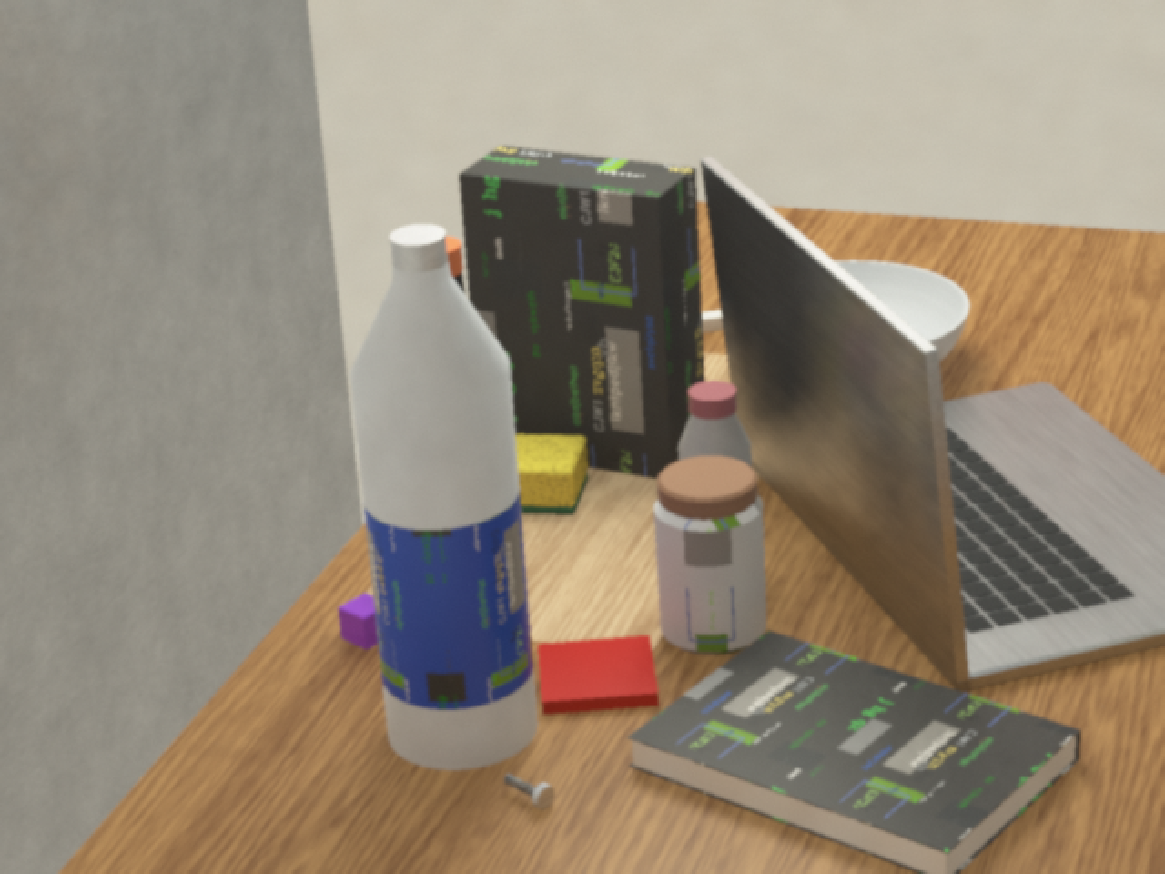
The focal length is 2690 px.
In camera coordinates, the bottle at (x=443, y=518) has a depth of 1.47 m.
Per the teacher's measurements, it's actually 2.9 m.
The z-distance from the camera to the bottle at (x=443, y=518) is 2.9 m.
